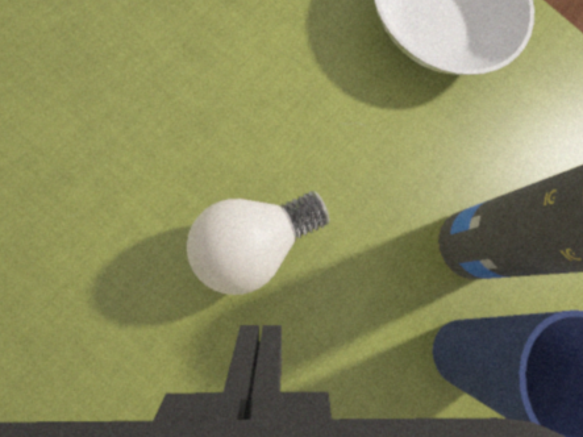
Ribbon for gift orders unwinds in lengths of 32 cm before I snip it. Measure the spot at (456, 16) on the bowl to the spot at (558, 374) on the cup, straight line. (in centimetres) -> roughly 28.6 cm
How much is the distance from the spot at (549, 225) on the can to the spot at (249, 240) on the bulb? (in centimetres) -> roughly 15.1 cm
